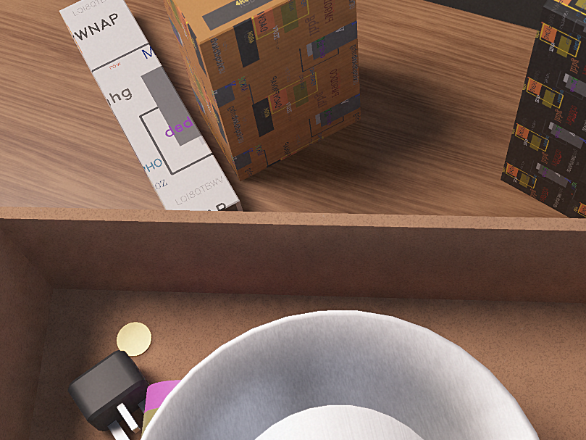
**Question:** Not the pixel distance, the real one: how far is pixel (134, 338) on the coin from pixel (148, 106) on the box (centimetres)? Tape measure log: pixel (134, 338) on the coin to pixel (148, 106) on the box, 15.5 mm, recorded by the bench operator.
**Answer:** About 15.5 cm, going by the photo. Is 15.5 mm a typo?

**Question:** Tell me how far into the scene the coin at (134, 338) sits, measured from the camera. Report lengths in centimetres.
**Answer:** The camera is 64.8 cm from the coin at (134, 338).

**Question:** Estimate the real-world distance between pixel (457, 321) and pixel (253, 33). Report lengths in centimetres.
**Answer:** Roughly 22.5 cm.

